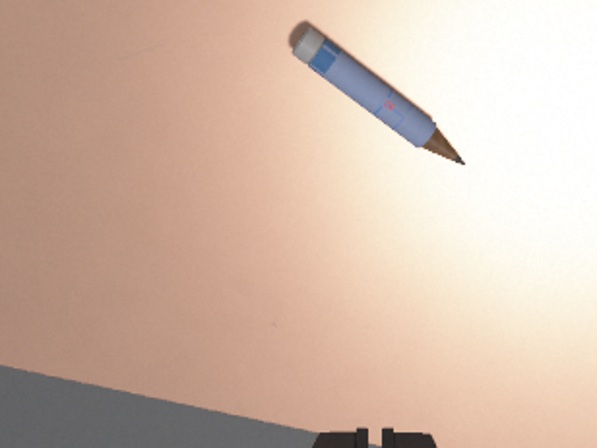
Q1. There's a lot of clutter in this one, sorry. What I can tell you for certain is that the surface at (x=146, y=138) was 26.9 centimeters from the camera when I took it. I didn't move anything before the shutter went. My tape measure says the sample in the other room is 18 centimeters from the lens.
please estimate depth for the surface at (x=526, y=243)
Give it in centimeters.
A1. roughly 26.9 centimeters

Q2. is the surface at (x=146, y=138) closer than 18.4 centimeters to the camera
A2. no

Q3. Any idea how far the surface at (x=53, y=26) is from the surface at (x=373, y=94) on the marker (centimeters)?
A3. roughly 10.5 centimeters

